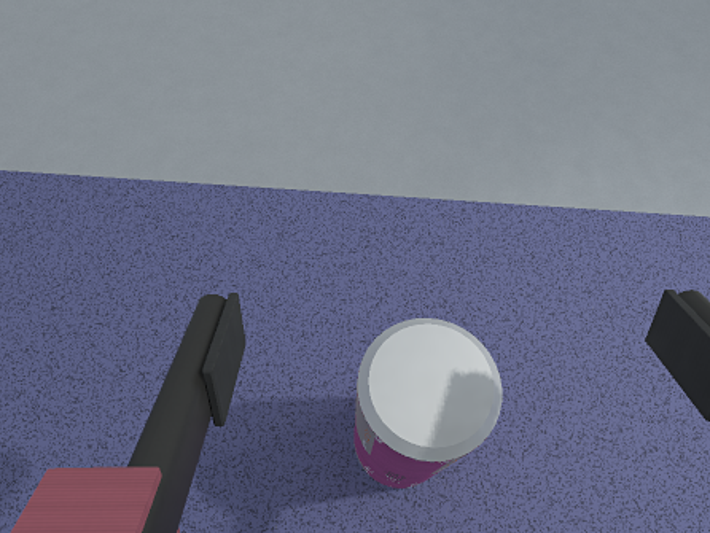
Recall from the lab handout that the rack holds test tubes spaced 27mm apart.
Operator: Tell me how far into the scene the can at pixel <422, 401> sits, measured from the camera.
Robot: Roughly 179mm.
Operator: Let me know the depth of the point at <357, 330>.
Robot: 333mm from the camera.
